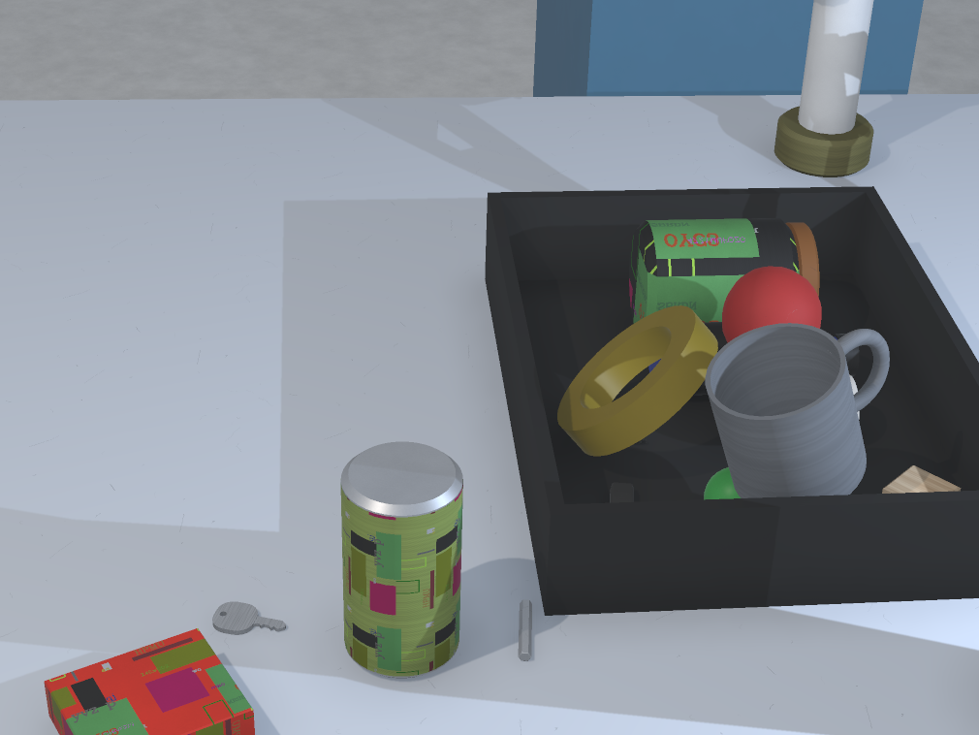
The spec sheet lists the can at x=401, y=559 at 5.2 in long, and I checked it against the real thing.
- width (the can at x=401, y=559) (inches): 2.5
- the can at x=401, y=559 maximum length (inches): 5.2
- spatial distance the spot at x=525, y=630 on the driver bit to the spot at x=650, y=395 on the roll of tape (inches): 7
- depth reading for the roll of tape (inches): 43.3
